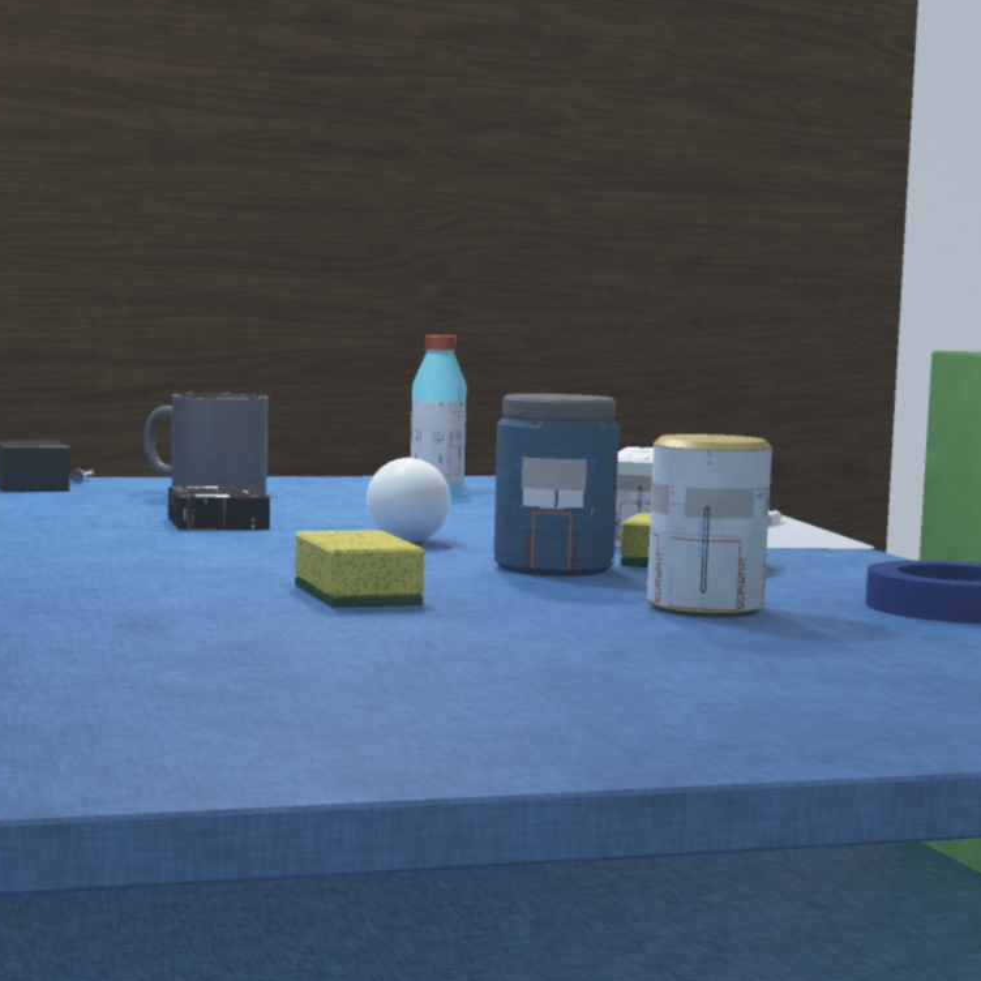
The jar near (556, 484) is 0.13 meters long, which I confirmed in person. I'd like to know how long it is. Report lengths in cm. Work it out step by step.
Real size = 13.0 cm (your figure)
Answer: 13.0 cm
